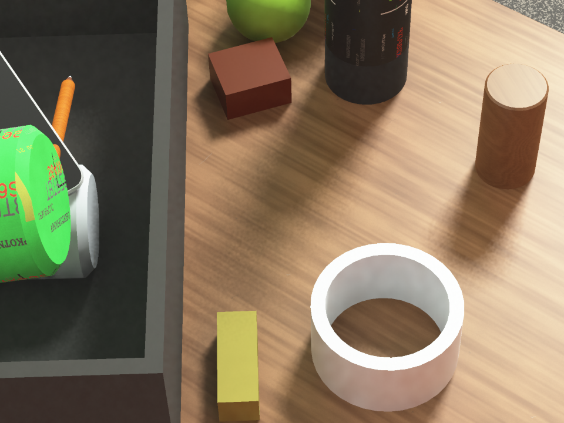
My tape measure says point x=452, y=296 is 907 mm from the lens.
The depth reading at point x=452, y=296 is 907 mm.
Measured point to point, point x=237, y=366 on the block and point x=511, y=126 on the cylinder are 230 mm apart.
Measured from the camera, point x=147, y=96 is 1068 mm away.
